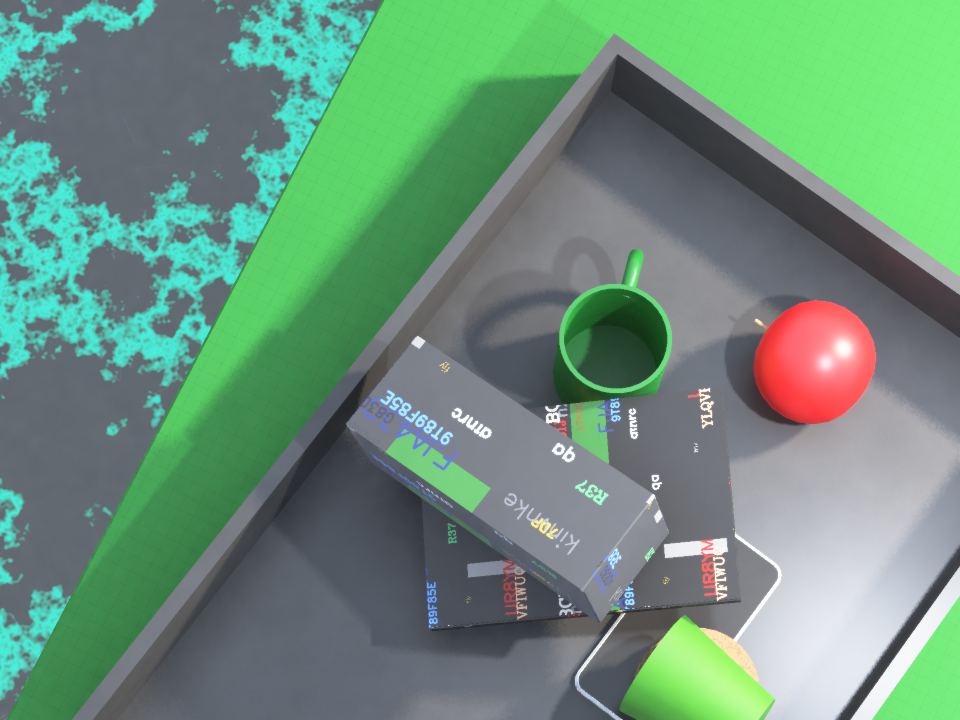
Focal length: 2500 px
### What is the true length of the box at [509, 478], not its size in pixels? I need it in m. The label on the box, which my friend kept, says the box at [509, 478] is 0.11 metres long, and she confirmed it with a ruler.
0.11 metres

